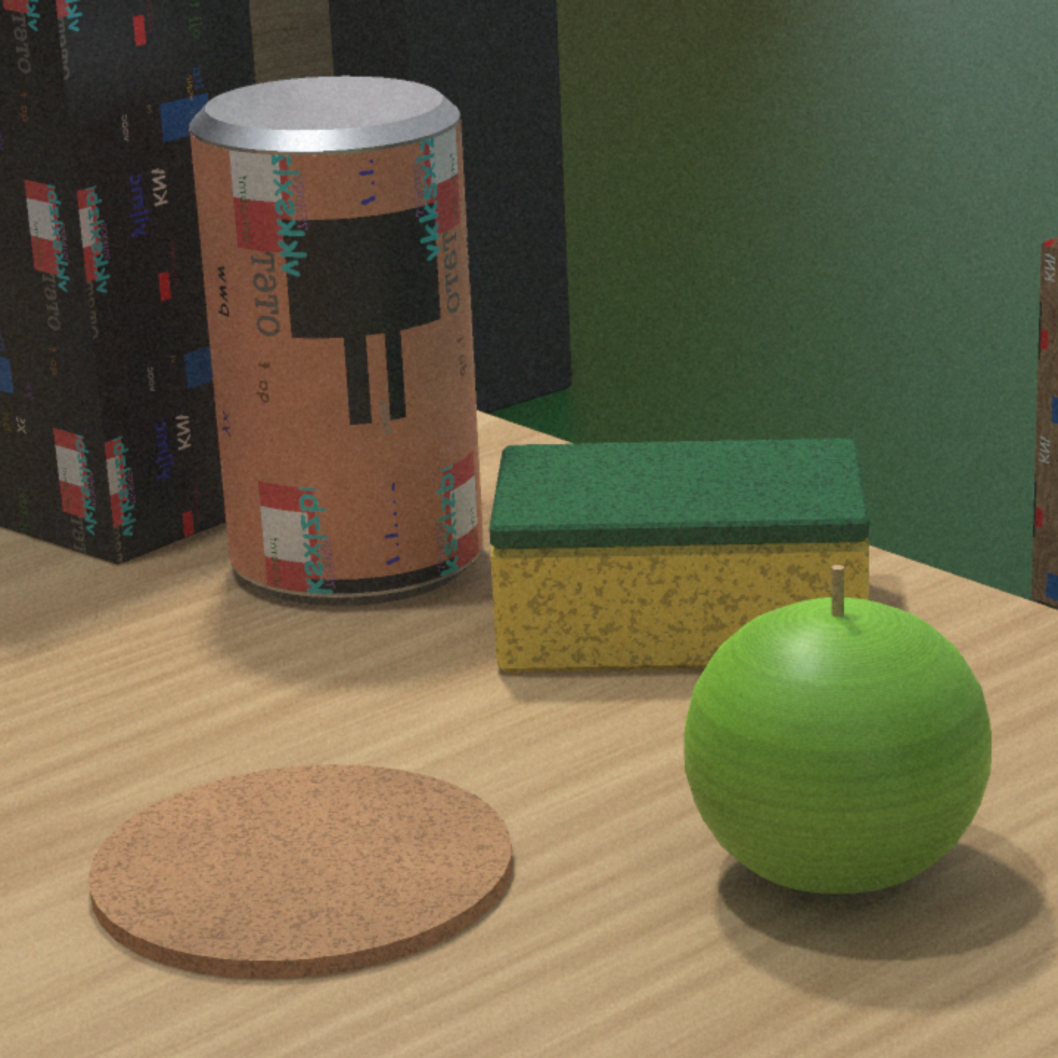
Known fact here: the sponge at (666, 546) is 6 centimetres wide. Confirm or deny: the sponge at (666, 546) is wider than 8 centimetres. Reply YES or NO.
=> NO.
